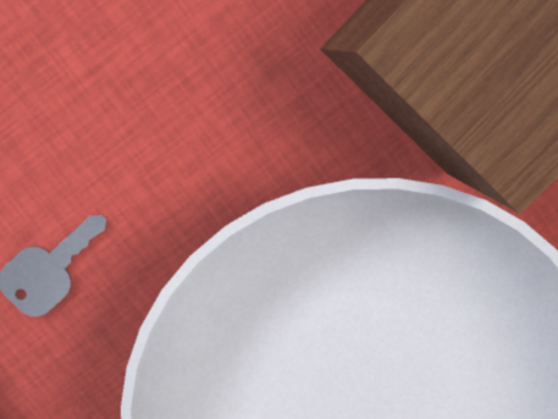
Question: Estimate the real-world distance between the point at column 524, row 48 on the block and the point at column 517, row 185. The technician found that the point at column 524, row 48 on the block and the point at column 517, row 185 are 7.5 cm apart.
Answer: 7.5 cm

